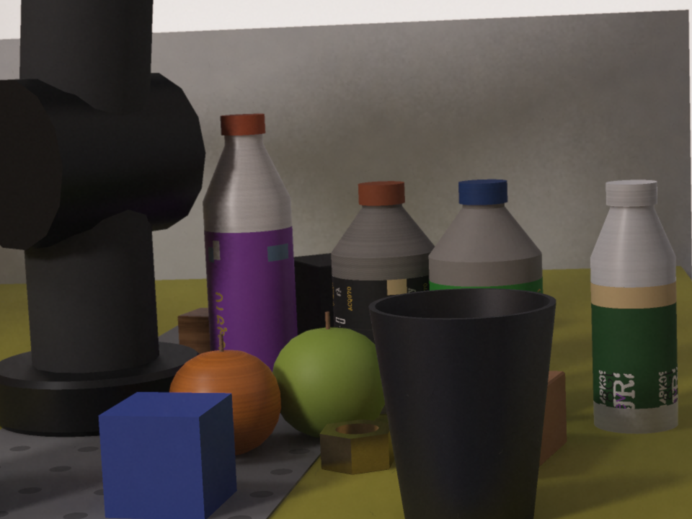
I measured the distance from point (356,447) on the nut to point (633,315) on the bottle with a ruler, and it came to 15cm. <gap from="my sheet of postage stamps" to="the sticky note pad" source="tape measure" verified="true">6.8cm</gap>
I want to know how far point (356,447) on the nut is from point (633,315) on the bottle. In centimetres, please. 15 cm
